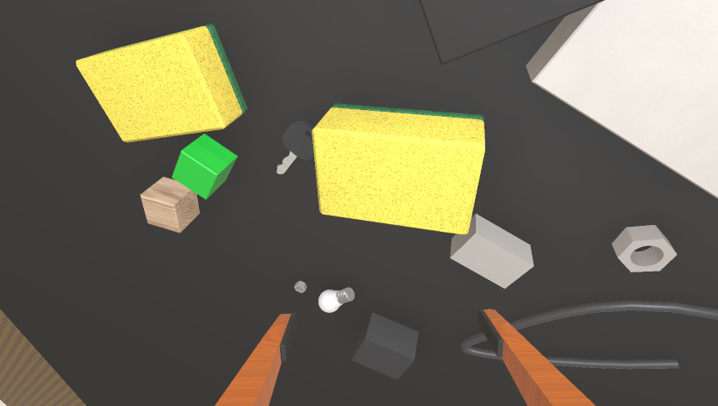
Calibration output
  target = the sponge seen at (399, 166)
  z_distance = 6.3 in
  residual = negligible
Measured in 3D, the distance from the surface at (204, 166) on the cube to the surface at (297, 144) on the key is 2 in.
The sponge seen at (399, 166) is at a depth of 6.3 in.
